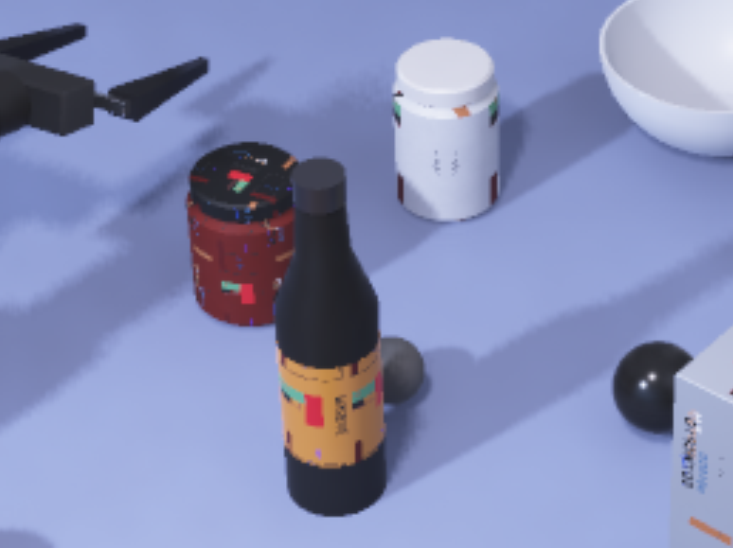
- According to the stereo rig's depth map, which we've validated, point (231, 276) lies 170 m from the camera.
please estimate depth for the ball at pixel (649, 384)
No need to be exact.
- About 164 centimetres
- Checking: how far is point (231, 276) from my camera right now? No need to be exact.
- It looks closer to 174 centimetres, so I'd double-check that 170 m.
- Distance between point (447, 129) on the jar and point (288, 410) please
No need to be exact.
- About 29 centimetres
